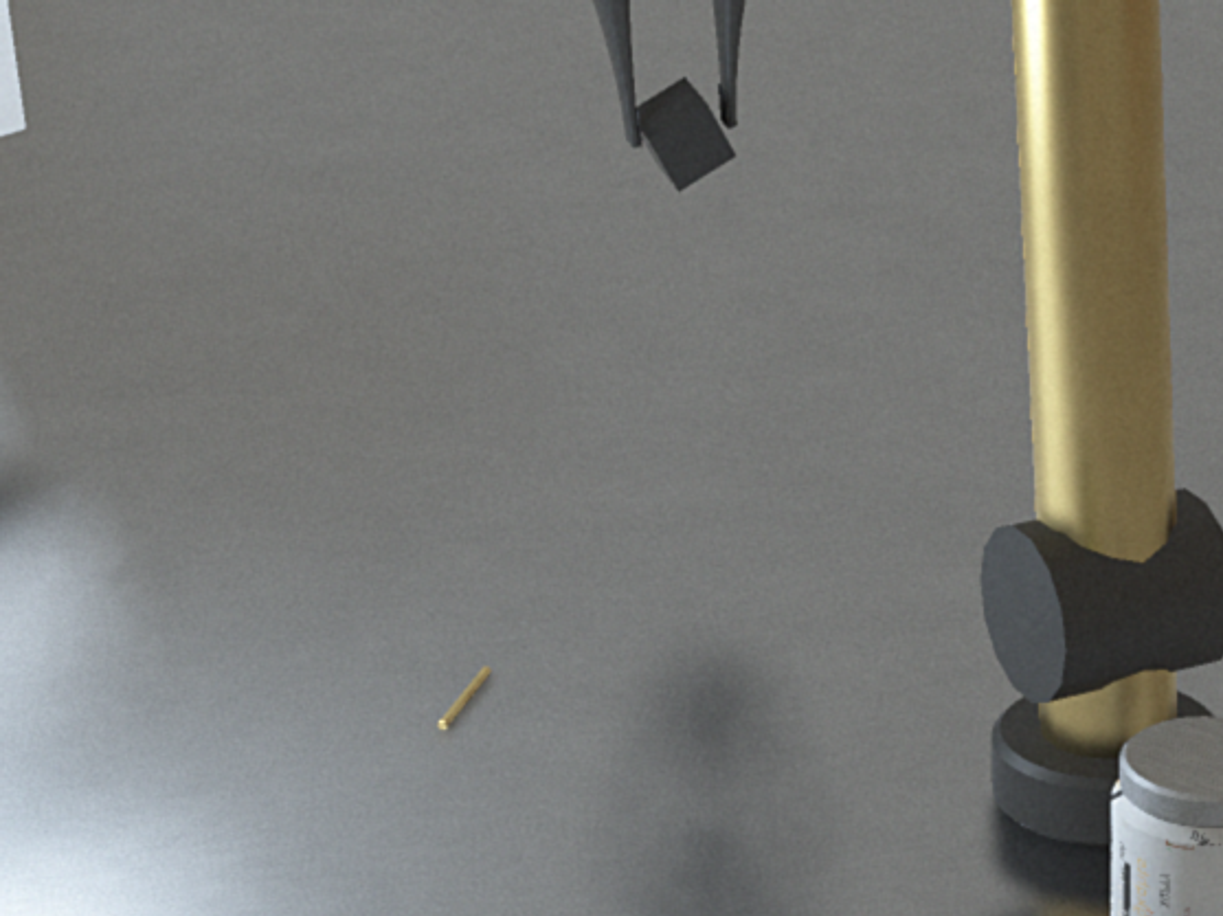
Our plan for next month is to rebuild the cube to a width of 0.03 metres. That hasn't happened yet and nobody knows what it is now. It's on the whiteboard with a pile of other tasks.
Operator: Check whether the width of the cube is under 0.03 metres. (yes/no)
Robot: no
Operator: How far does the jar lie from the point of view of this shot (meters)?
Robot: The jar has a depth from the camera of 1.2 metres.
